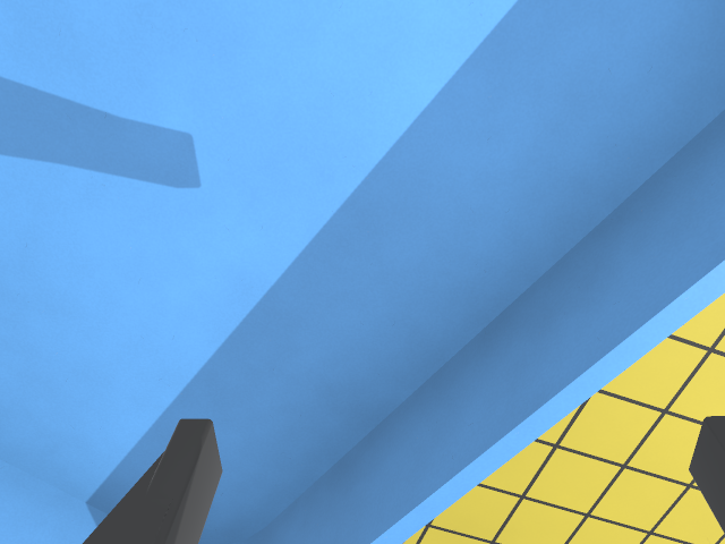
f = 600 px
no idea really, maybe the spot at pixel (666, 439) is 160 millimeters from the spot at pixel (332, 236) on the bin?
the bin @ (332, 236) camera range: 182 millimeters
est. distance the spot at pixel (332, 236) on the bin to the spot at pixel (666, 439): 145 millimeters
